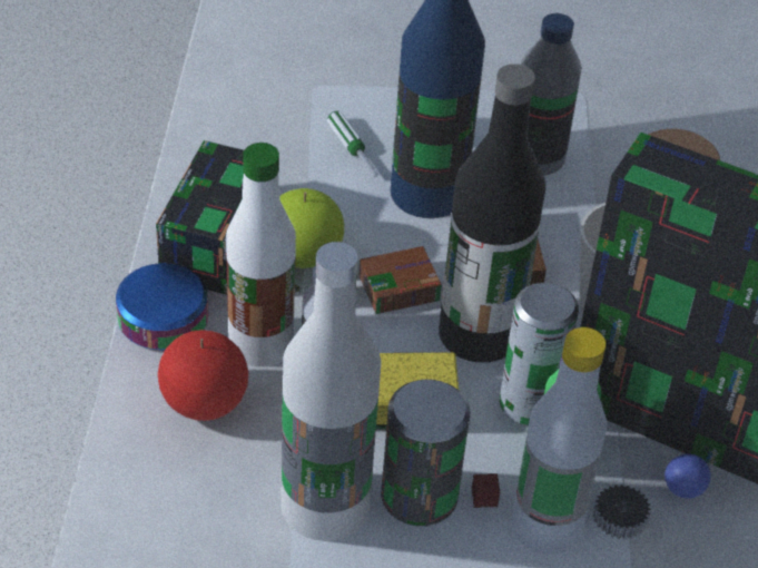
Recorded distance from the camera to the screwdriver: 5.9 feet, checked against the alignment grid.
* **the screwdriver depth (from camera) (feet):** 5.9
